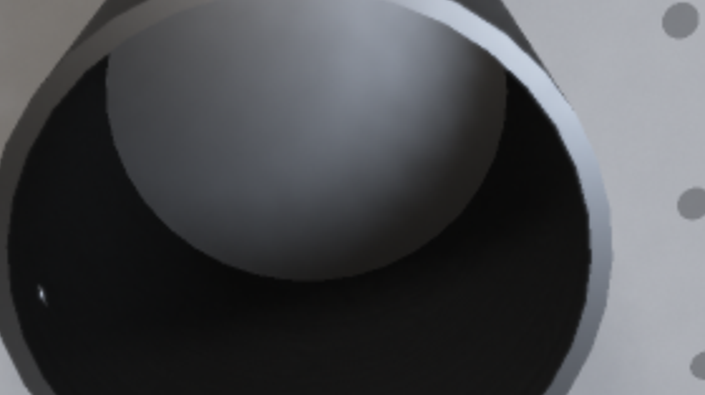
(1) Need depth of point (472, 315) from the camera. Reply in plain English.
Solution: The distance from the camera to point (472, 315) is 20.6 cm.
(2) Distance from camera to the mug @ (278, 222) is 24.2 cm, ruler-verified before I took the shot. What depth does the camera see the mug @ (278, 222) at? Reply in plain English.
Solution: The camera sees the mug @ (278, 222) at a depth of 24.2 cm.
